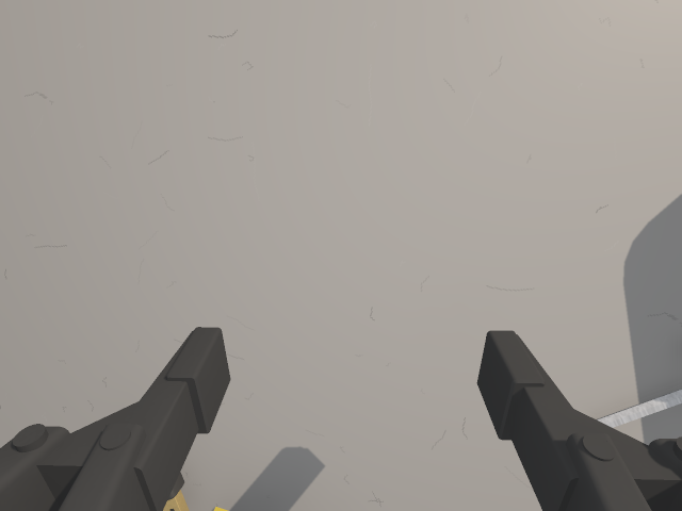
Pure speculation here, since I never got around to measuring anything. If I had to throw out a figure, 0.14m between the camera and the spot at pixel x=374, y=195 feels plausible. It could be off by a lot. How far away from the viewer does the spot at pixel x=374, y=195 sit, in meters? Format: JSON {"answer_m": 0.131}
